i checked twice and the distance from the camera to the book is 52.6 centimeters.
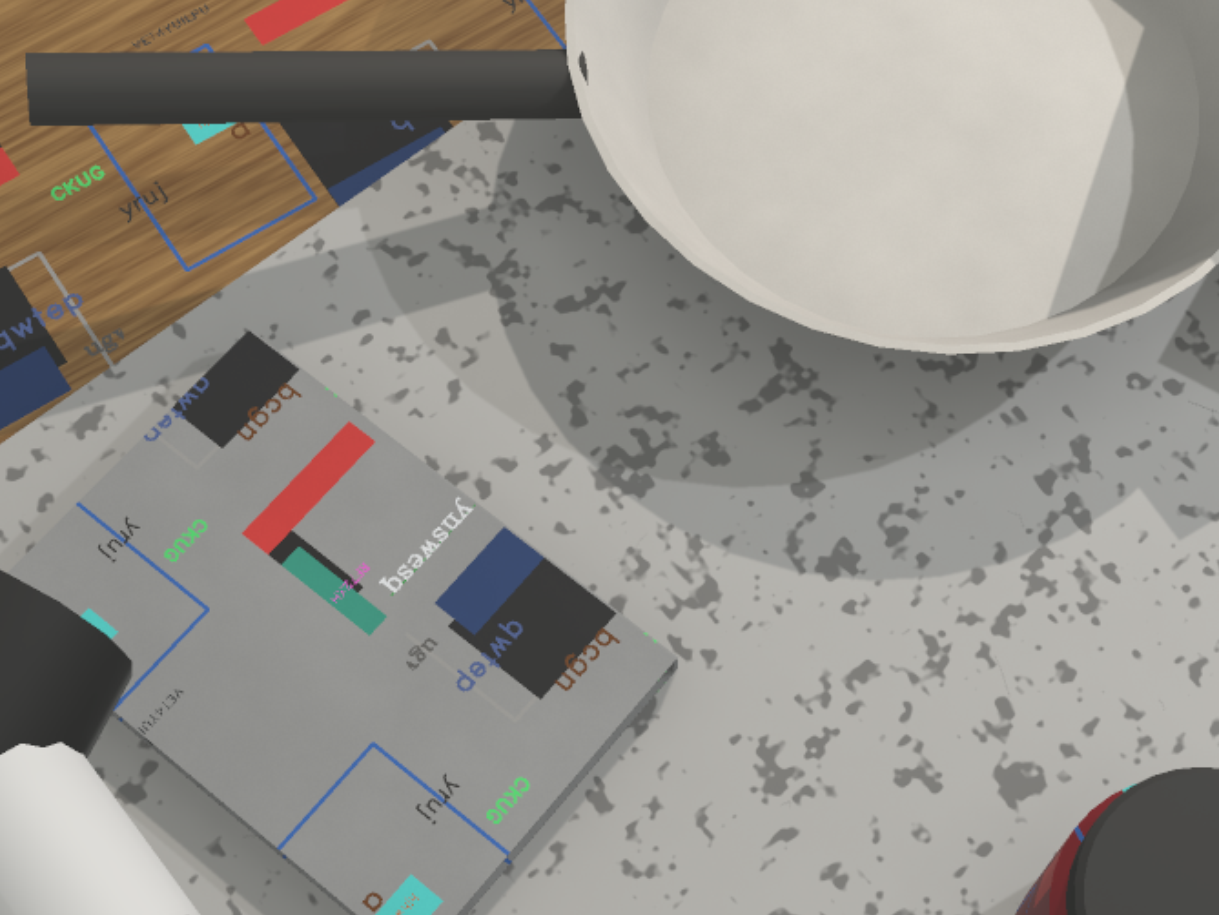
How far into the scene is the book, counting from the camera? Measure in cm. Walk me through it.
Depth = 52.6 cm (your figure)
No estimate is needed, so the answer is 52.6 cm.
